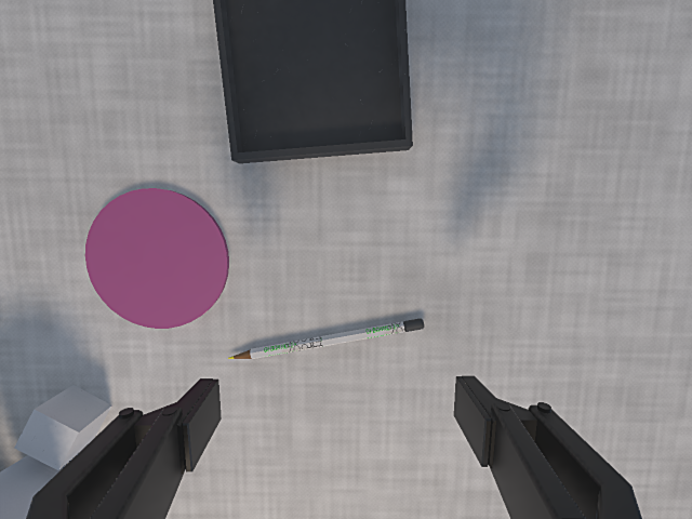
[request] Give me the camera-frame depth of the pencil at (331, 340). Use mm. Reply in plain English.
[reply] Close to 215 mm.
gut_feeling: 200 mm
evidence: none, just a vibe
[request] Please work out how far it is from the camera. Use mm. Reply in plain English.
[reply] It's roughly 215 mm from the lens.
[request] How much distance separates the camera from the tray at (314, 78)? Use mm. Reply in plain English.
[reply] The camera is 199 mm from the tray at (314, 78).
